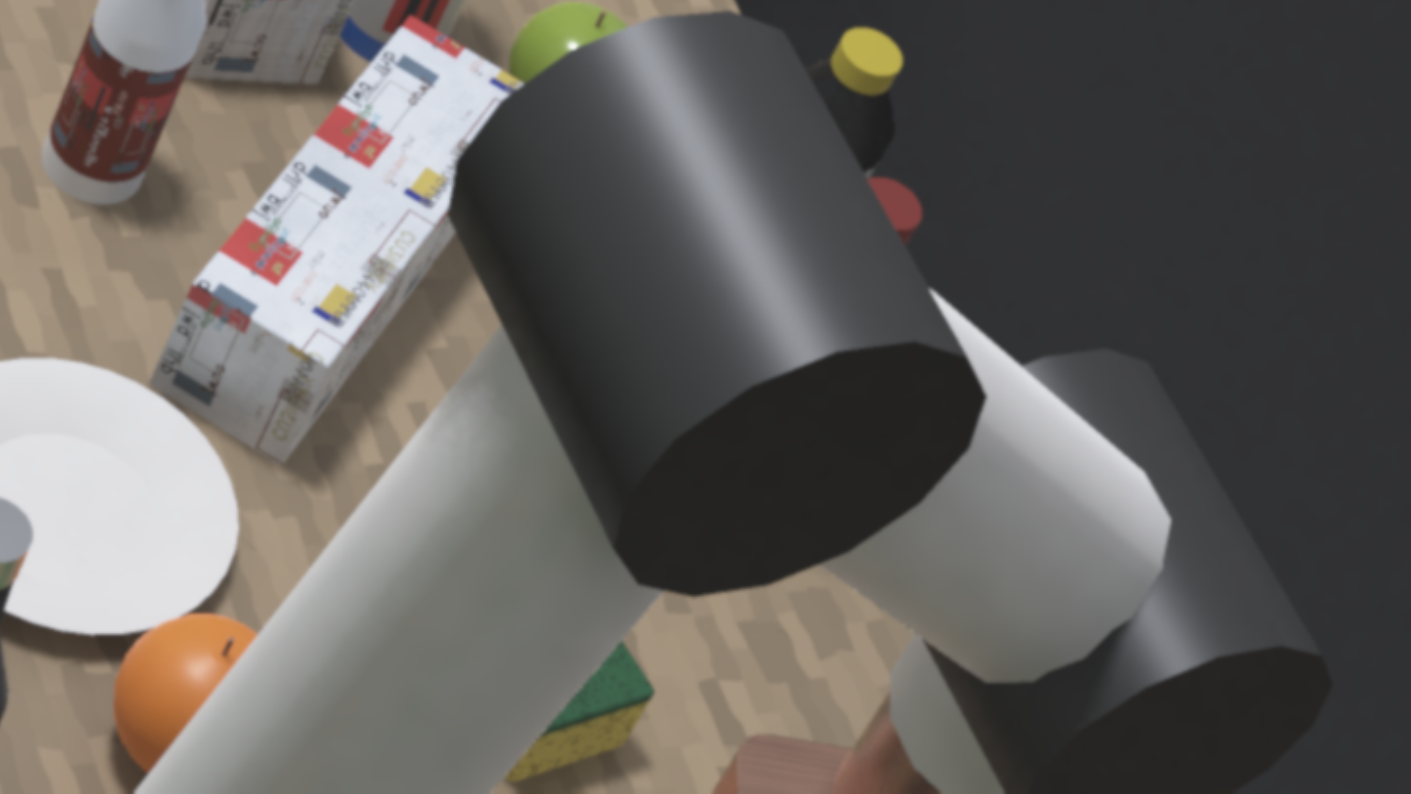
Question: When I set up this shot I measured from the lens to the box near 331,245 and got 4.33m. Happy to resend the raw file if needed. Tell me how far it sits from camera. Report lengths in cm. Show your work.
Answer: Distance = 433.0 cm (from the question)
There's nothing to calculate: the depth is 433.0 cm.
